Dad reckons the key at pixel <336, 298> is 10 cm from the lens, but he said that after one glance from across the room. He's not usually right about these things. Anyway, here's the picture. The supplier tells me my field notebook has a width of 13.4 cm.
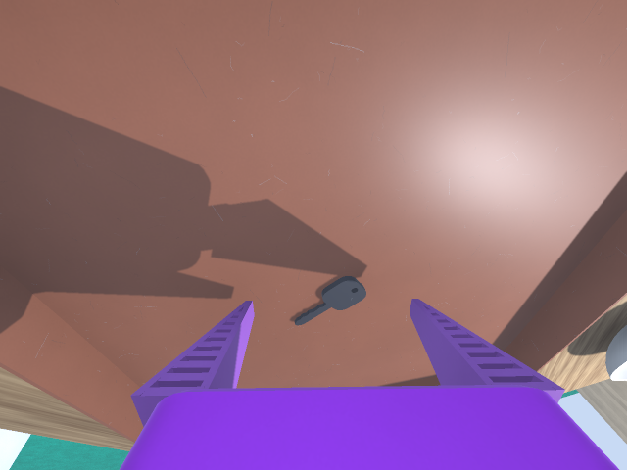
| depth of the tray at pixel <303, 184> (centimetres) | 9.7 |
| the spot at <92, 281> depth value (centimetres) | 10.9 |
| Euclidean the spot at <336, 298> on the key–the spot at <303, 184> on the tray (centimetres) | 7.2 |
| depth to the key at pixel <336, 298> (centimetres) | 13.8 |
